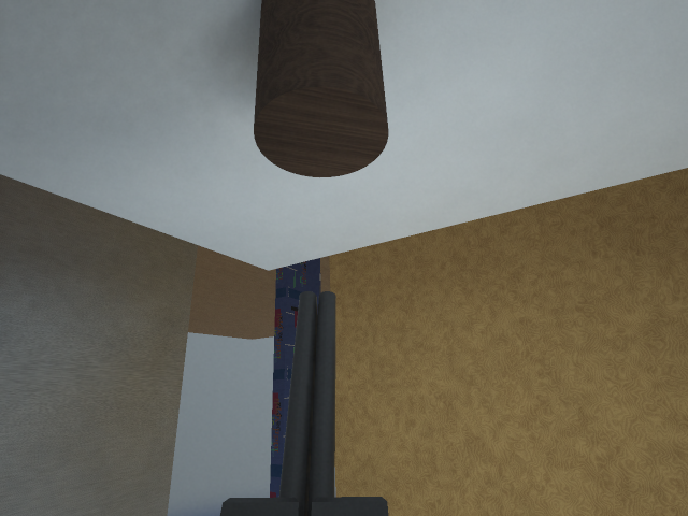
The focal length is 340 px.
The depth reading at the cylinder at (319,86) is 125 mm.
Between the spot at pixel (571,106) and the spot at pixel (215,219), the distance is 344 mm.
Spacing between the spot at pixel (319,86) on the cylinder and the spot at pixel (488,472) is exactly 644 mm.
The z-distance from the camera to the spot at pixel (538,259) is 610 mm.
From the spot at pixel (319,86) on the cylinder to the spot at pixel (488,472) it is 644 mm.
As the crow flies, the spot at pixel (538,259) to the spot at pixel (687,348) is 226 mm.
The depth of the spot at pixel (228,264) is 2570 mm.
